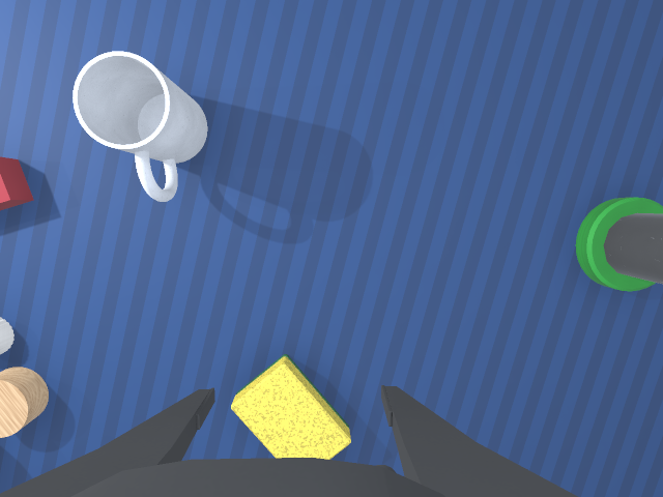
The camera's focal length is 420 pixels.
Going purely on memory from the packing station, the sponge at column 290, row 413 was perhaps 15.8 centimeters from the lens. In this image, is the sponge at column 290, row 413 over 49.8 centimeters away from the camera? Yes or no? No
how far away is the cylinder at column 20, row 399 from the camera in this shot About 37.9 centimeters
